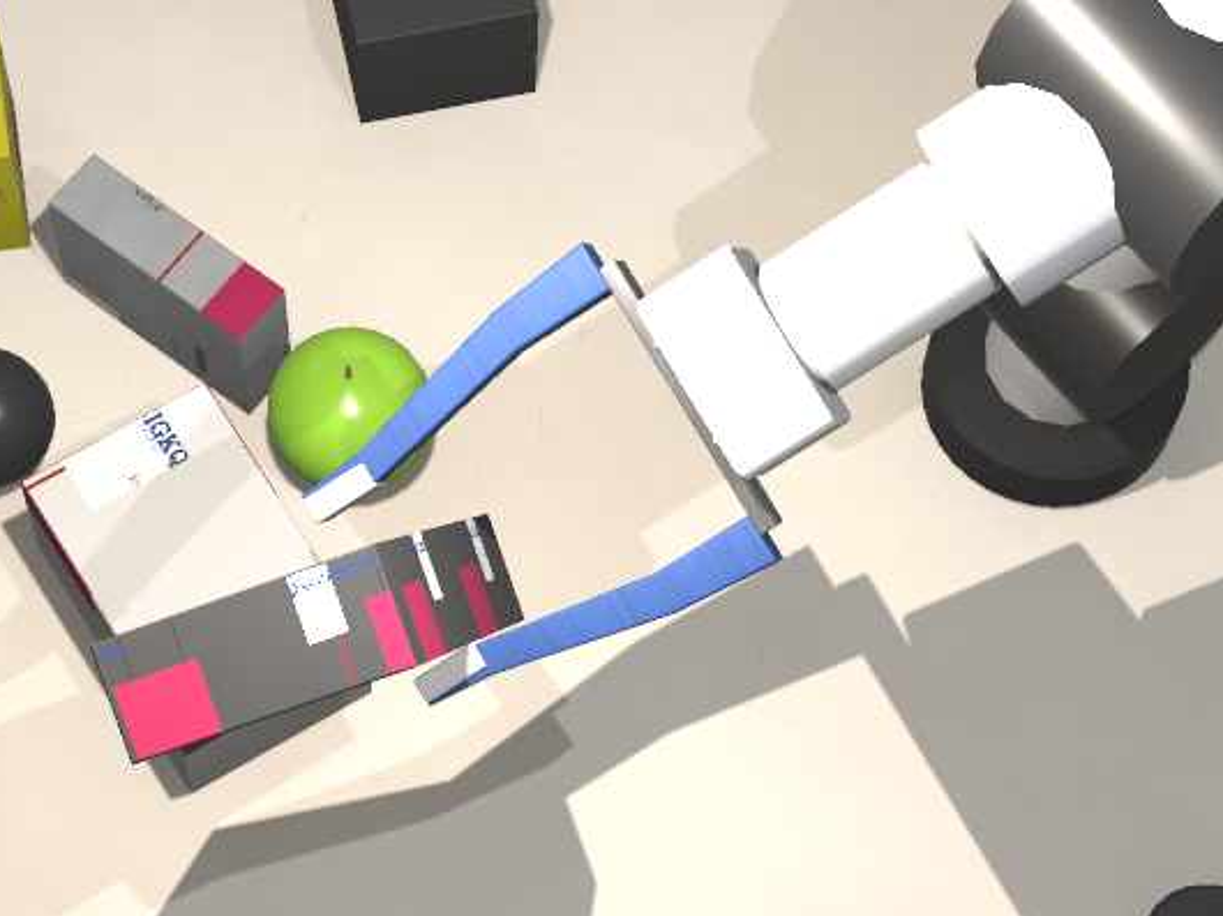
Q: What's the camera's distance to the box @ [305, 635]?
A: Roughly 1062 millimeters.
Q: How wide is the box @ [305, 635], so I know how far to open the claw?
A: Somewhere near 37 millimeters.
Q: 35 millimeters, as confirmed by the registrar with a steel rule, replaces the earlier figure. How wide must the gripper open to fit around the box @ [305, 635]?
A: The stated value is 35 millimeters.
